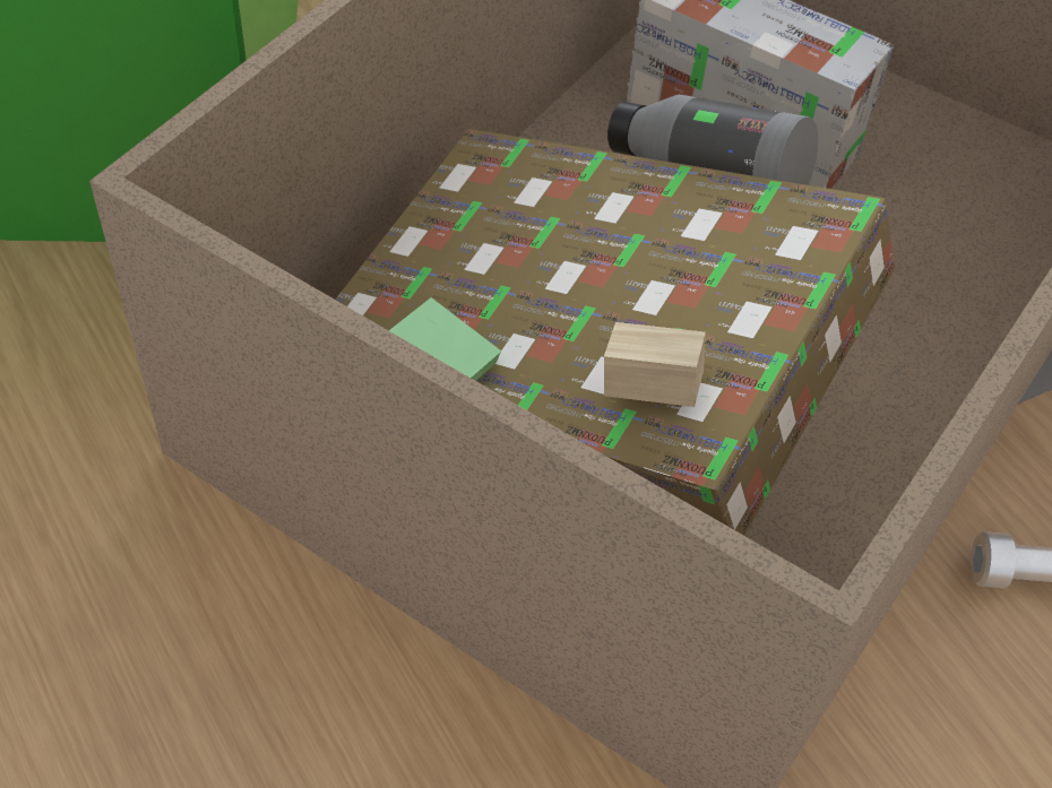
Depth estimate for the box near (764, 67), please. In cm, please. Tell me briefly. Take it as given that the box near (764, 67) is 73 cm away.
The depth is 73 cm.
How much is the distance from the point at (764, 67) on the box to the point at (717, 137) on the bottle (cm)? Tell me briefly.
I get 14.9 cm.
